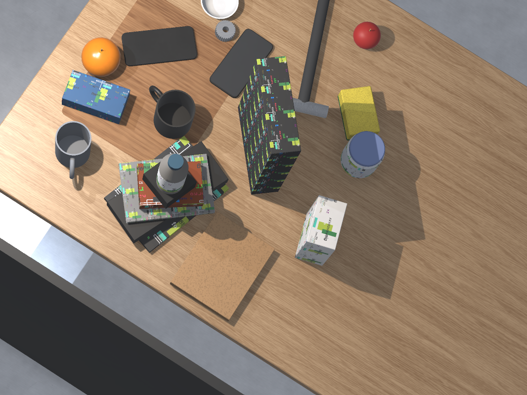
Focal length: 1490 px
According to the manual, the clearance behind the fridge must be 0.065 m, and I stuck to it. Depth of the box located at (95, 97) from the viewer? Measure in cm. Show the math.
True size: about 7.6 cm
Opposite edges: (89, 113), (101, 79)
Apparent size = sqrt((101 - 89)^2 + (113 - 79)^2) = 36 px
Depth = focal length * true size / apparent size = 1490 * 7.6 / 36 = 314.6 cm
